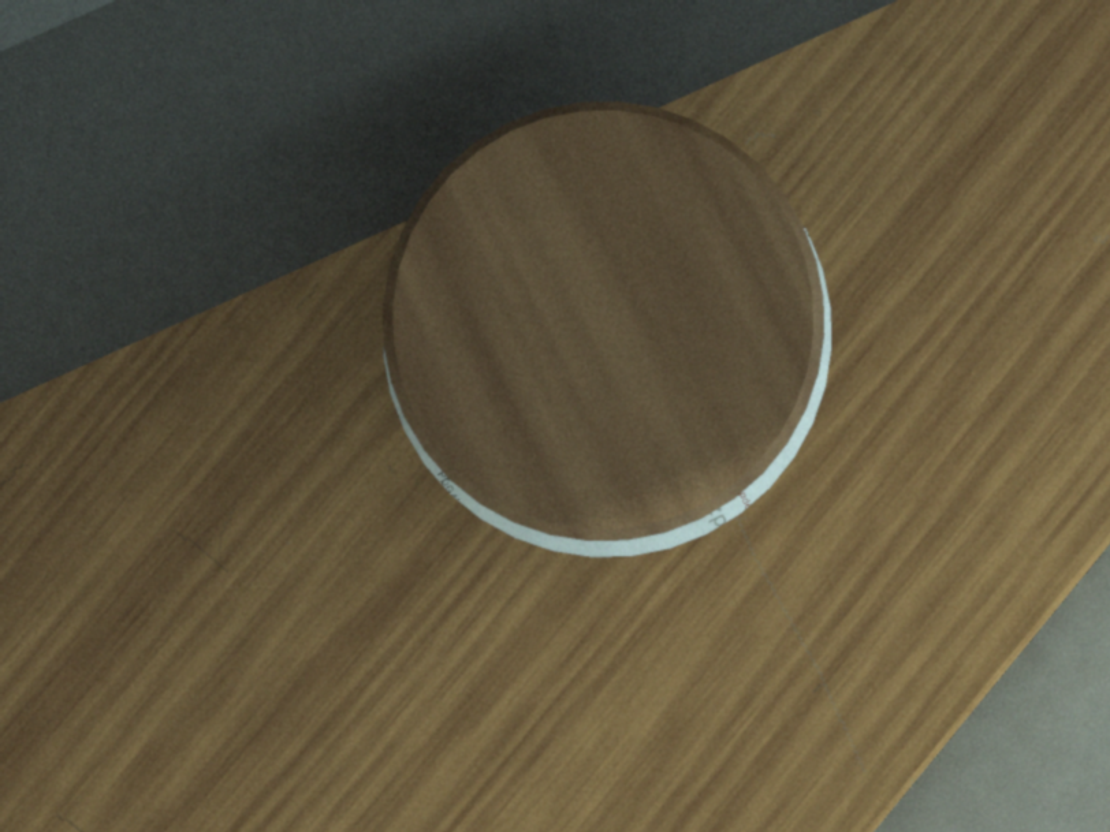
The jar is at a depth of 9.9 inches.
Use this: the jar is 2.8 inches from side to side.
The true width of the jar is 2.8 inches.
